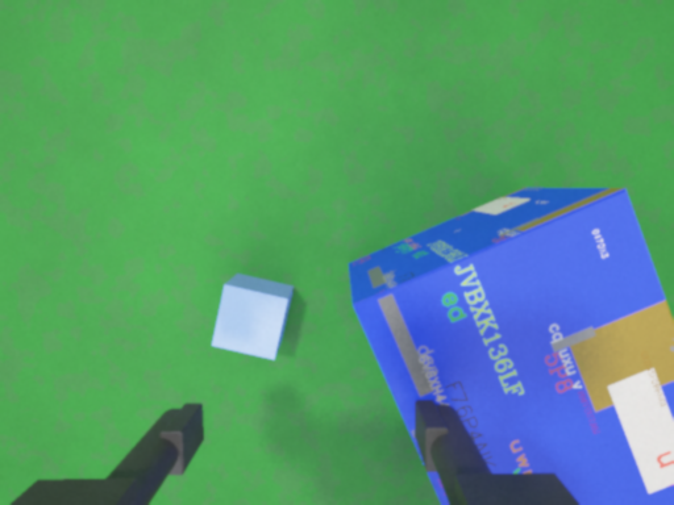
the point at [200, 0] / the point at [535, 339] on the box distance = 21.2 centimeters
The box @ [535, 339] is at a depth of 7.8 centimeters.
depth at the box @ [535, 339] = 7.8 centimeters
